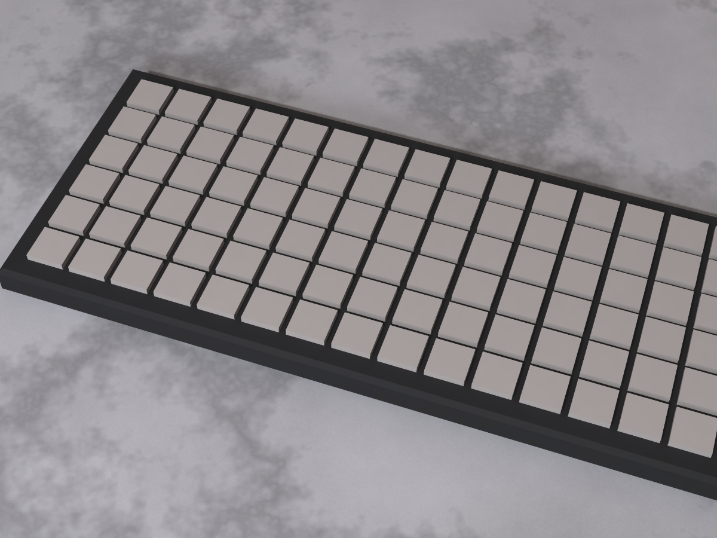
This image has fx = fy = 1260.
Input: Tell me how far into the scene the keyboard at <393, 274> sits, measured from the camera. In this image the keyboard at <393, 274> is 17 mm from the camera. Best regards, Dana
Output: It looks closer to 513 mm, so I'd double-check that 17 mm.
